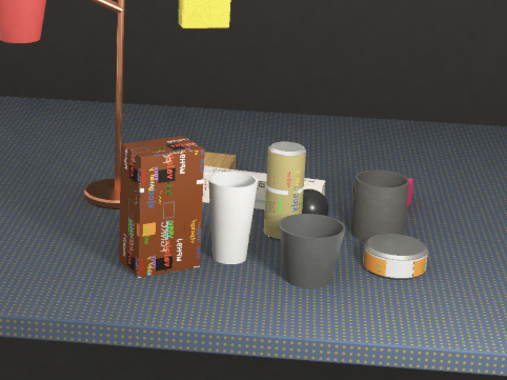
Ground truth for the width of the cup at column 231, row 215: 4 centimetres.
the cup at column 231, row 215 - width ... 4 centimetres
